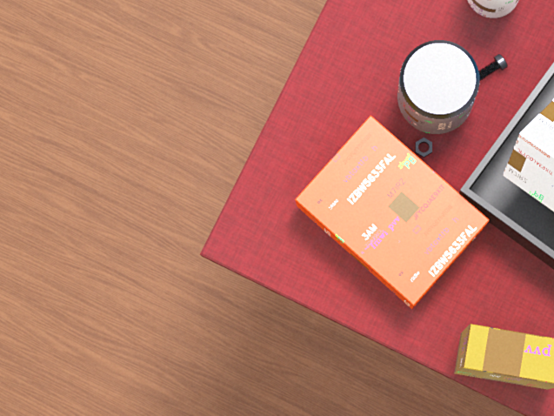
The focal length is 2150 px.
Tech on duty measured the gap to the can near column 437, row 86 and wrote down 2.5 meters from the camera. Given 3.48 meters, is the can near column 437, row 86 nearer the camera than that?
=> yes
